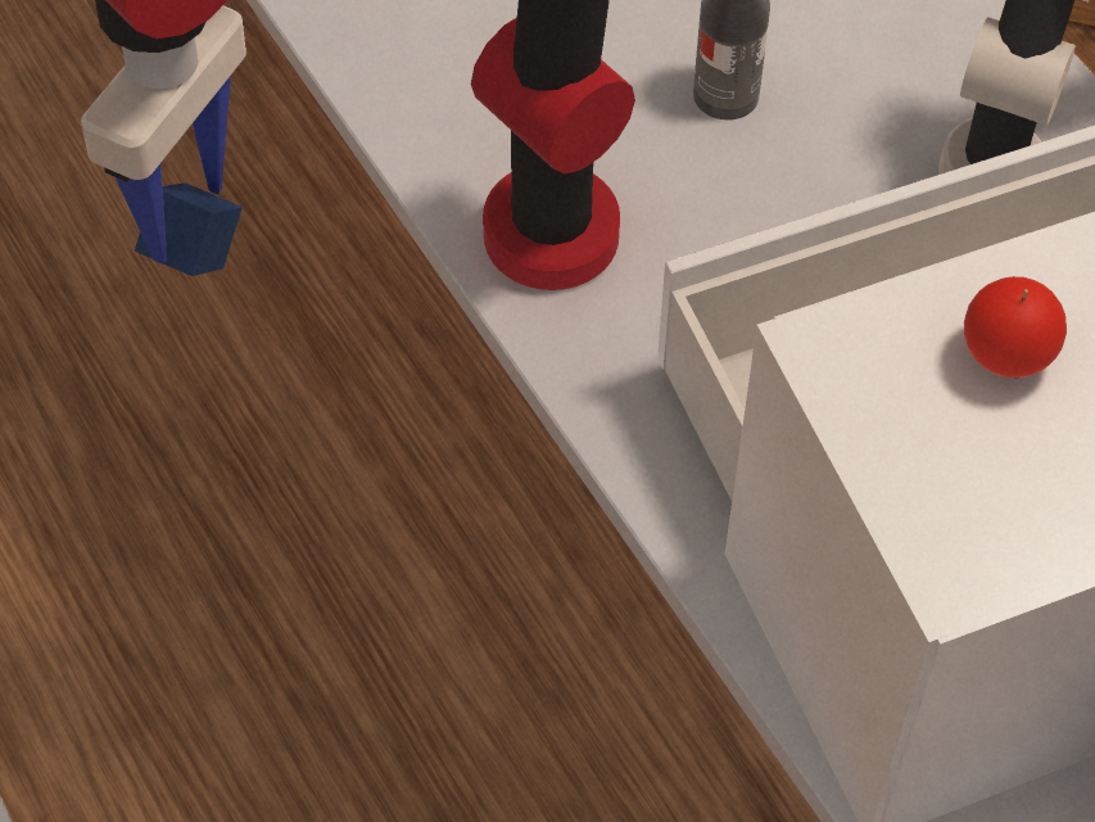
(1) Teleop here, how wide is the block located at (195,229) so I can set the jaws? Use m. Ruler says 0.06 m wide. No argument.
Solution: 0.06 m
